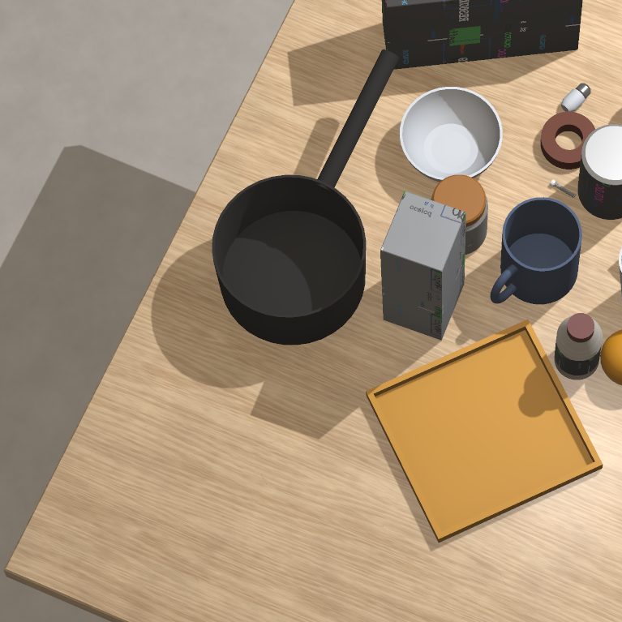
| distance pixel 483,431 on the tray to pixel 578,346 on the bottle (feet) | 0.5 |
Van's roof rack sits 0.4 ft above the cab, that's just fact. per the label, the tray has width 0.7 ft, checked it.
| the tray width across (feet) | 0.7 |
